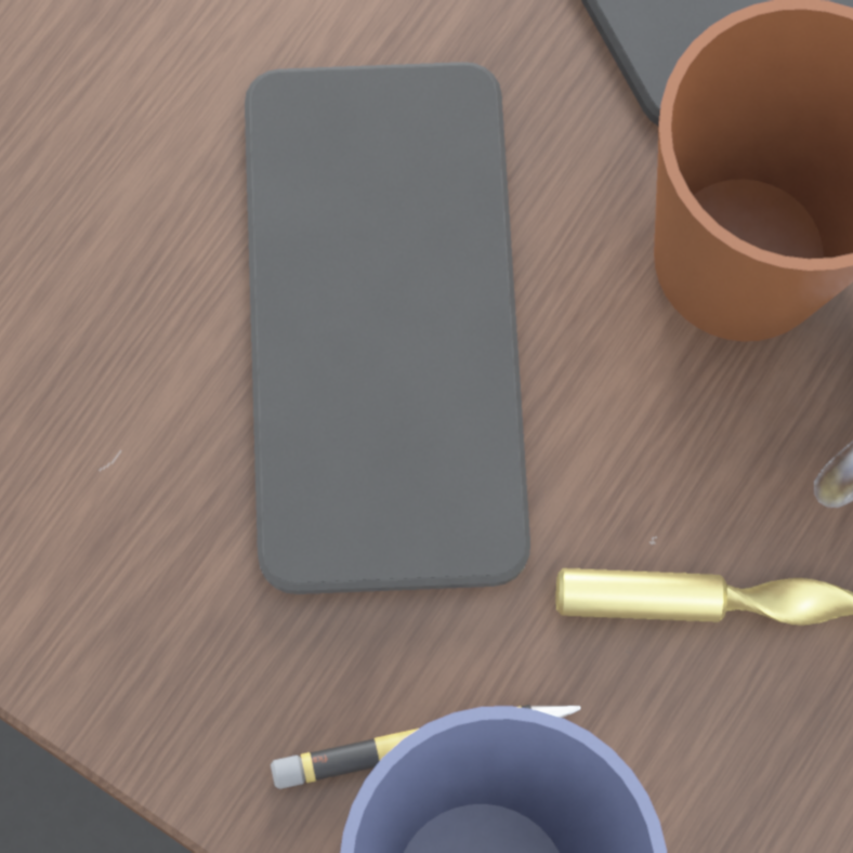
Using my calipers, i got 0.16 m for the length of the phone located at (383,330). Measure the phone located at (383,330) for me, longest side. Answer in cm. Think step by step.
Actual size = 16.0 cm (as stated)
There's nothing to calculate: the length is 16.0 cm.
